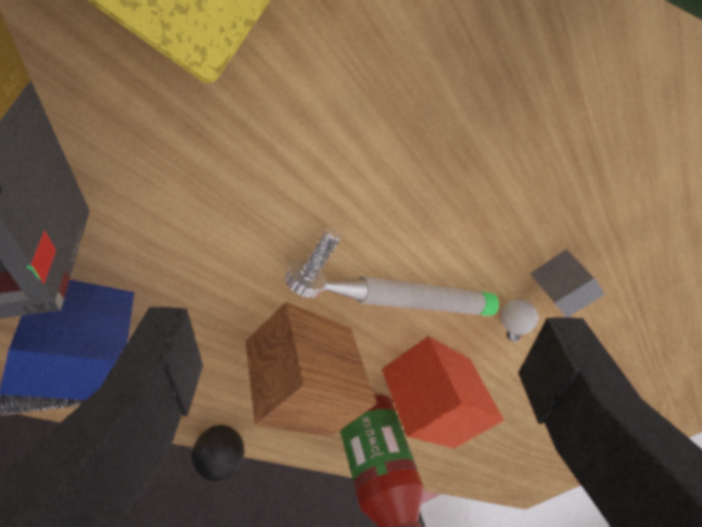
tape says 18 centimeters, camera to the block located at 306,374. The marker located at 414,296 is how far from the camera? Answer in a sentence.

It's 21.3 centimeters away.

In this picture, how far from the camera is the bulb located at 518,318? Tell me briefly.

Depth: 24.9 centimeters.

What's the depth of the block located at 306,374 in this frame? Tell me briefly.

18 centimeters from the camera.

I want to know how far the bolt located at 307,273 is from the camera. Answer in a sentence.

It's 17.9 centimeters away.

